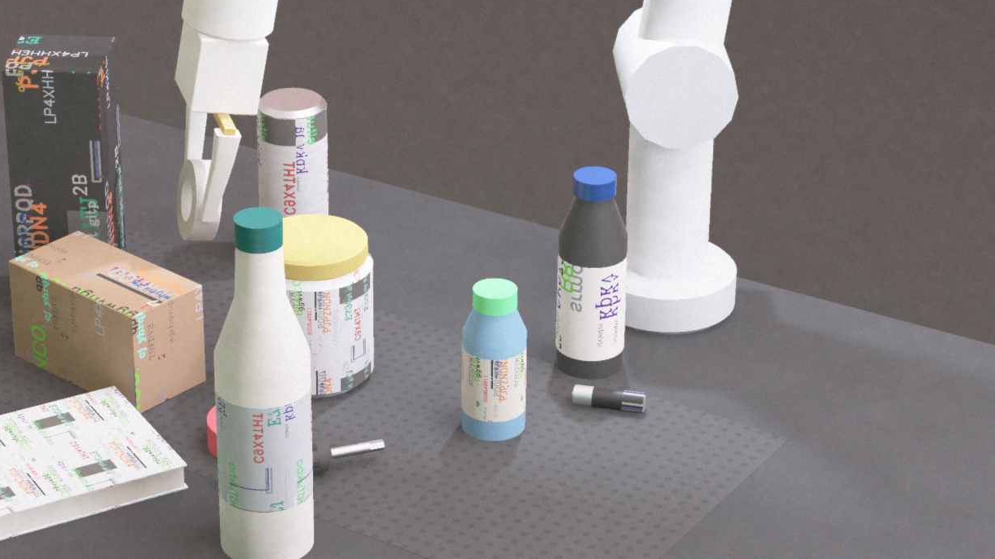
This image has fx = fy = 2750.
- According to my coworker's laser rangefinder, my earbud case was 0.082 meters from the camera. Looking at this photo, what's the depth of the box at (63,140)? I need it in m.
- 1.98 meters
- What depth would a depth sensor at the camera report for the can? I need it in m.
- 2.06 meters
